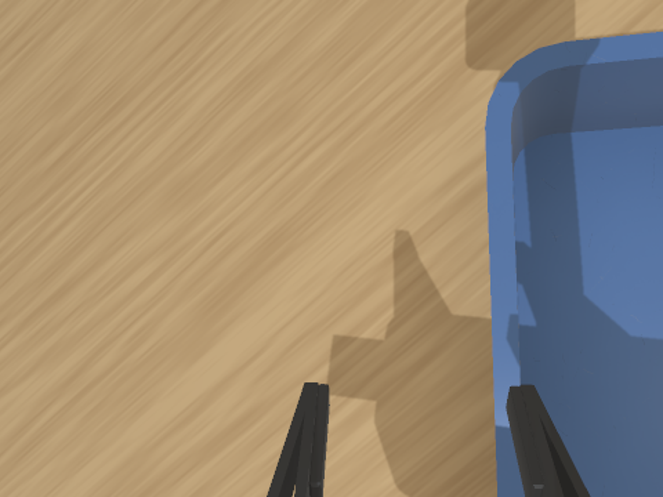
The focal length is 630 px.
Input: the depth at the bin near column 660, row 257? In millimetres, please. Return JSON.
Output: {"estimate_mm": 205}
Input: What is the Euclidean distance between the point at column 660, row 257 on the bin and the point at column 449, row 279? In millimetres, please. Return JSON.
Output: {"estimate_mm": 72}
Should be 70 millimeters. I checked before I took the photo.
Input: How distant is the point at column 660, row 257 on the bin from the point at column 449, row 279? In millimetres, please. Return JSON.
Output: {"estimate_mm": 70}
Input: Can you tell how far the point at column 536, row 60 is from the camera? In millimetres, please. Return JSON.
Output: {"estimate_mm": 155}
